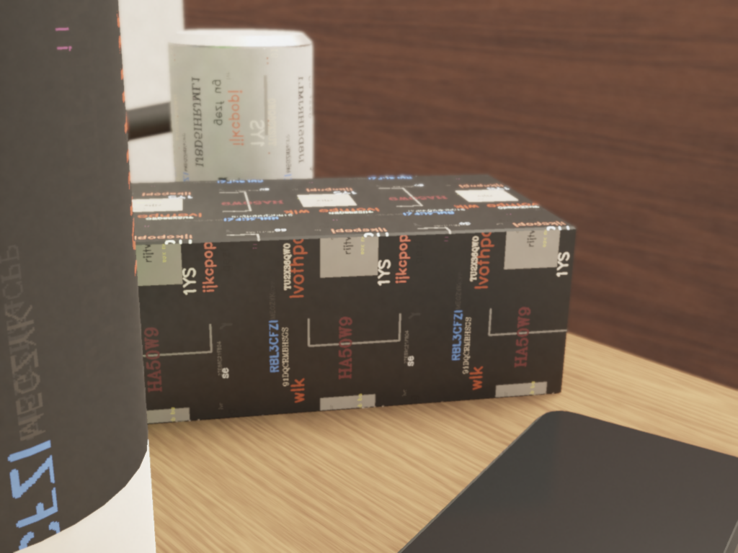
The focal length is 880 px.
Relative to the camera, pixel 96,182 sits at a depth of 16 centimetres.
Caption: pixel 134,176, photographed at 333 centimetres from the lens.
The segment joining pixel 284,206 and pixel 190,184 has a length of 5 centimetres.
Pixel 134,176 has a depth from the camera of 333 centimetres.
